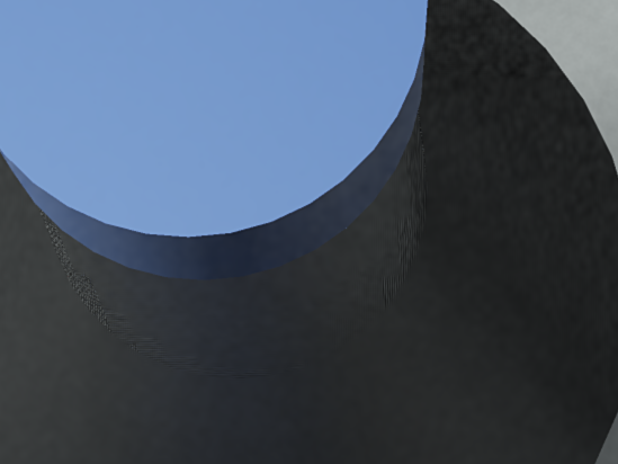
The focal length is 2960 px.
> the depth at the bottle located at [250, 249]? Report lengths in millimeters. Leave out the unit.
191
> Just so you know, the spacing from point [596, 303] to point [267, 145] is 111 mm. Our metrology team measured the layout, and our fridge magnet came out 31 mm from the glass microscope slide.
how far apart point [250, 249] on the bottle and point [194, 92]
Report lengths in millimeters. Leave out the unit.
12
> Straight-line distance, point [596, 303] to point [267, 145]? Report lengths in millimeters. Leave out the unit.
111
